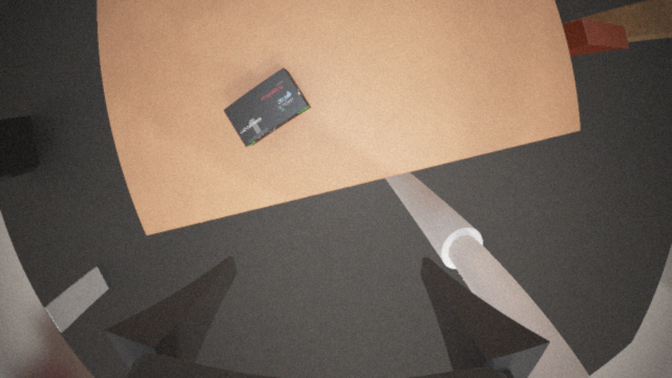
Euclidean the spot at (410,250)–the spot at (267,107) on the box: 134.3 cm
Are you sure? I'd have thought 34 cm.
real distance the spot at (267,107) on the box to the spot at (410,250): 134.3 cm
